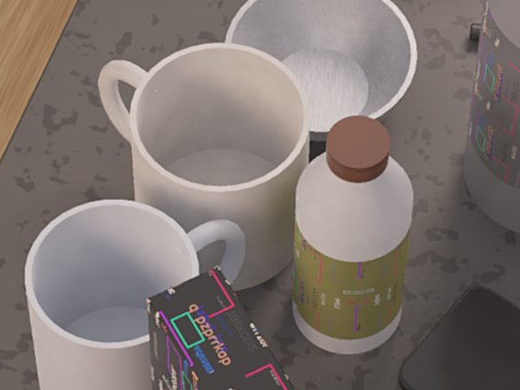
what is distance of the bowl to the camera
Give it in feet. 4.6 feet
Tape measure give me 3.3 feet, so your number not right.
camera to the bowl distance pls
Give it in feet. 3.3 feet
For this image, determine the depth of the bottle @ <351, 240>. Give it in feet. 2.9 feet
